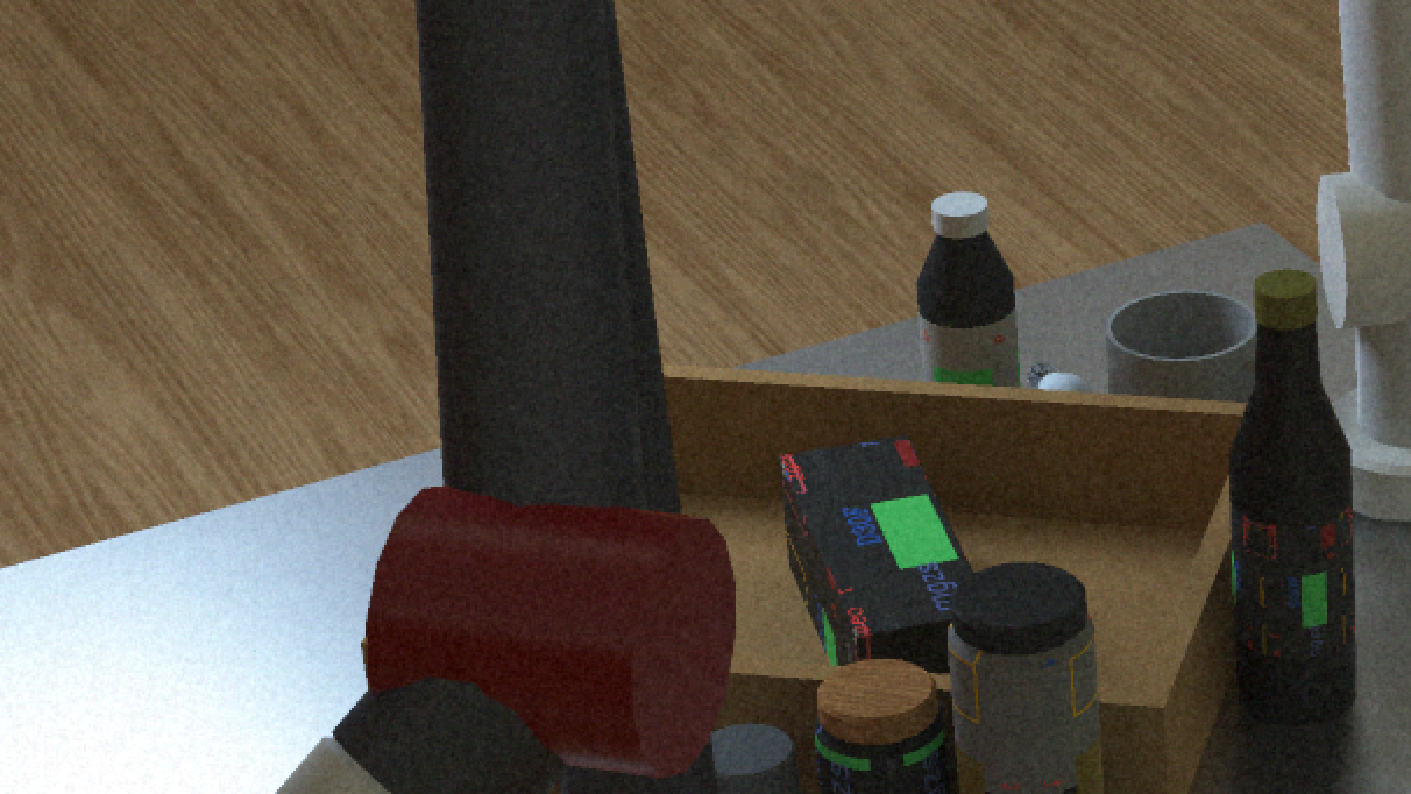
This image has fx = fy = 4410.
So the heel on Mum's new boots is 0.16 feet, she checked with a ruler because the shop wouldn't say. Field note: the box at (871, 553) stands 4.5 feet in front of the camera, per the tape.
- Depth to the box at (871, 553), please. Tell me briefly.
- 4.5 feet.
